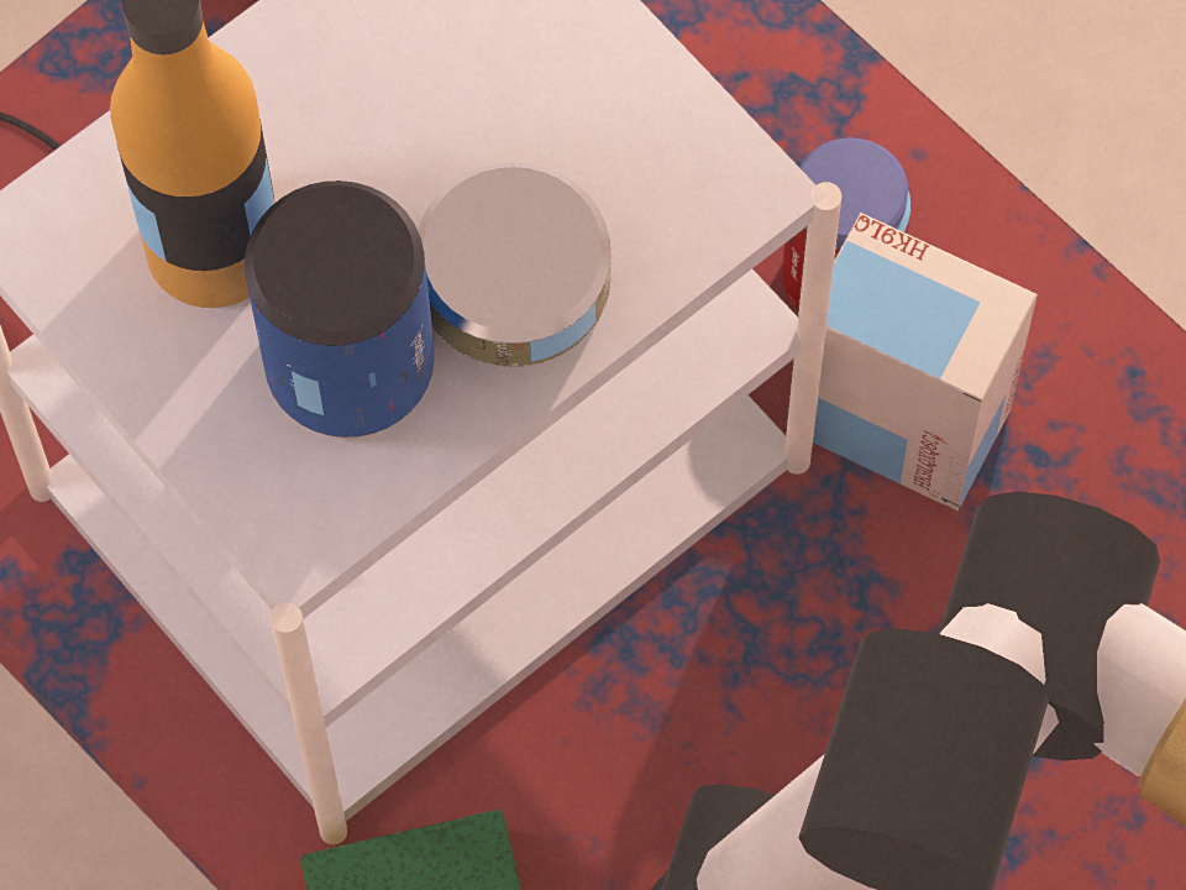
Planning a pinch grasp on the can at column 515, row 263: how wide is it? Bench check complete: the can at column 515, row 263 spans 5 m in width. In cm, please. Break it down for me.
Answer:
5 m can't be right, so I'll go by the picture.
Depth ≈ 180.2 cm
Endpoints: (427, 276), (609, 250)
Span in the image = √((609 − 427)² + (276 − 250)²) = 184 px
Focal length ≈ 4190 px
Physical span = depth × span in the image ÷ focal length = 180.2 × 184 ÷ 4190 = 7.9 cm
